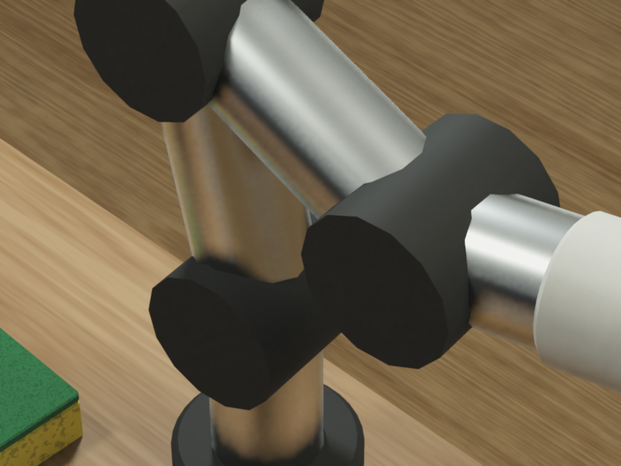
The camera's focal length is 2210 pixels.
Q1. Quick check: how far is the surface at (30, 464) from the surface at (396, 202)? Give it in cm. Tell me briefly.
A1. Straight-line distance, the surface at (30, 464) to the surface at (396, 202): 37.1 centimeters.

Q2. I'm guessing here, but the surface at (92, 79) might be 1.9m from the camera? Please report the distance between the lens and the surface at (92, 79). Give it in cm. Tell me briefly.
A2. The surface at (92, 79) sits 296.9 centimeters from the camera.

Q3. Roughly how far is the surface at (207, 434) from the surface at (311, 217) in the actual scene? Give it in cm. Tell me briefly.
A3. Straight-line distance, the surface at (207, 434) to the surface at (311, 217): 15.8 centimeters.

